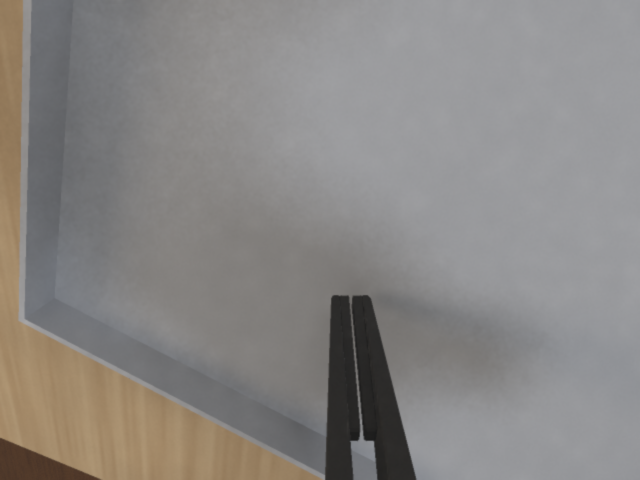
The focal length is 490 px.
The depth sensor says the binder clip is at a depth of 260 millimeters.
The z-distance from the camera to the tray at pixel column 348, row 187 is 114 millimeters.
